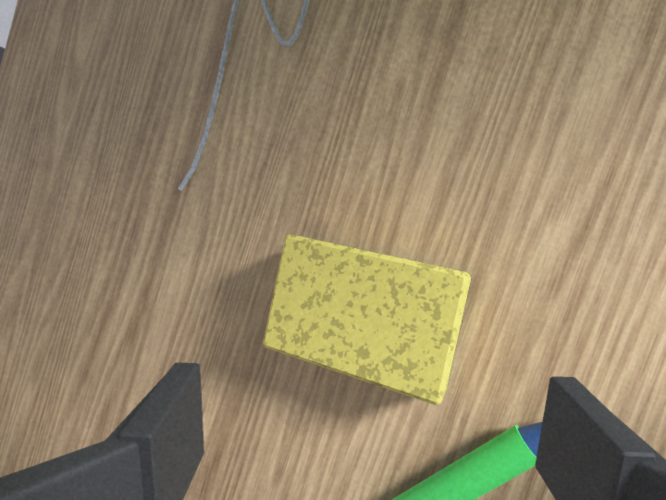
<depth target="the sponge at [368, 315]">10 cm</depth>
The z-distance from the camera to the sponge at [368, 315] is 10 cm.
